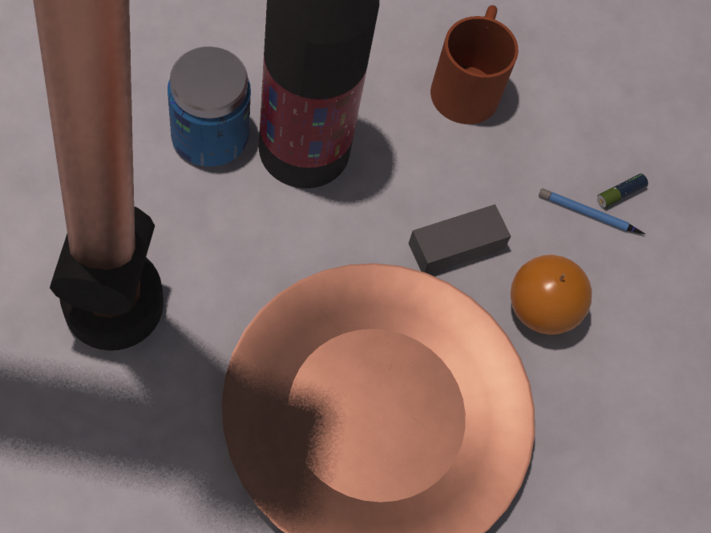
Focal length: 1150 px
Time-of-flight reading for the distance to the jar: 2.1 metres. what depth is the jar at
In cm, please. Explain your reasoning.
Depth = 210.0 cm (from the question)
No estimate is needed, so the answer is 210.0 cm.
